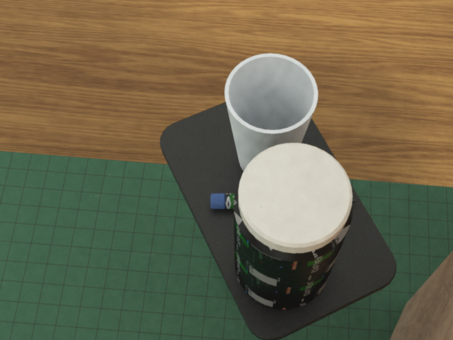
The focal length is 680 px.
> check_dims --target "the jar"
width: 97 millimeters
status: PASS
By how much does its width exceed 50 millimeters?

47 millimeters

